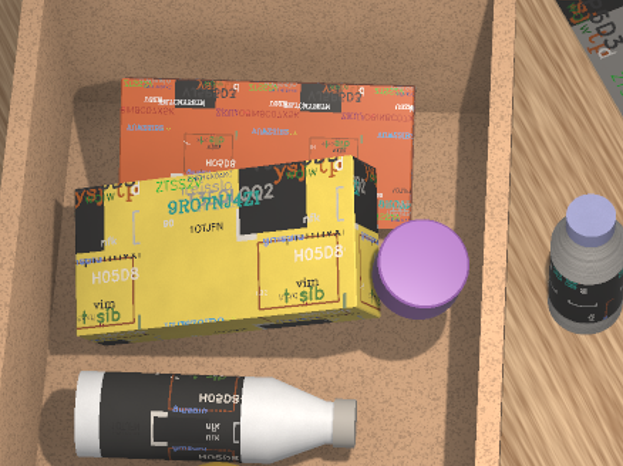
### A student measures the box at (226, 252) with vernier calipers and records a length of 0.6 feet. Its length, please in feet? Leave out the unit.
0.6

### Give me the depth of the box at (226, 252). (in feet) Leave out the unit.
6.7

